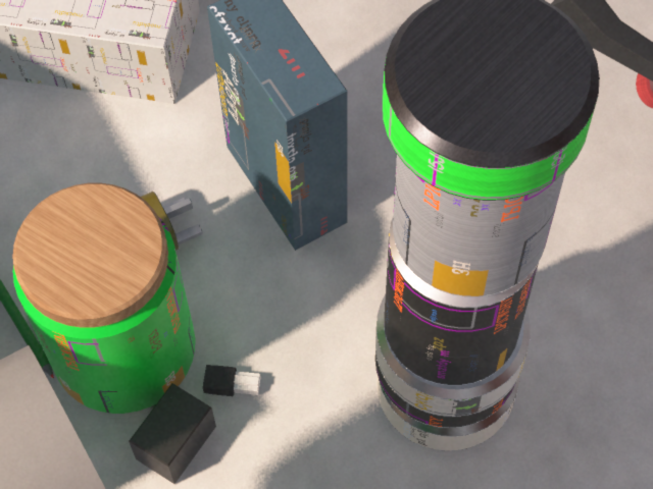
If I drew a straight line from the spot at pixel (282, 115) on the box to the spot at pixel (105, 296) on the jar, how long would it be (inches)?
5.5 inches
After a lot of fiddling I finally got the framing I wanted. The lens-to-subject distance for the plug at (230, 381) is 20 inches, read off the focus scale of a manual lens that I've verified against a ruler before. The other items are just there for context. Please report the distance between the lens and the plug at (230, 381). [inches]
20 inches
